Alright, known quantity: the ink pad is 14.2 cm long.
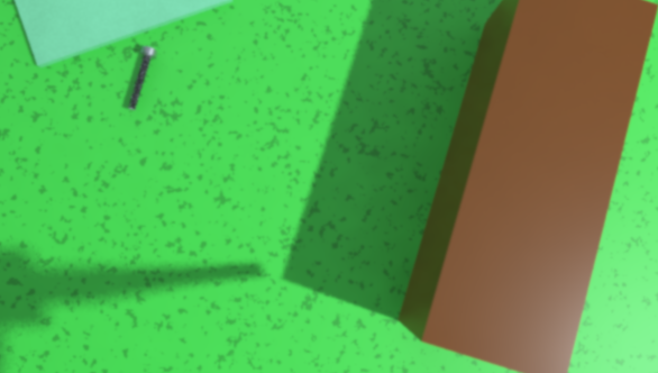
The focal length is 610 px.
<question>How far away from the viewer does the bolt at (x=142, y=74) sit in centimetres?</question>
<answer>22.2</answer>
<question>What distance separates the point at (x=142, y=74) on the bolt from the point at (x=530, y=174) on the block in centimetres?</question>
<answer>13.9</answer>
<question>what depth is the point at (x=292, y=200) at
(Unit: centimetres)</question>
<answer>22.2</answer>
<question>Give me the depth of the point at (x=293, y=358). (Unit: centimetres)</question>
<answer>21.6</answer>
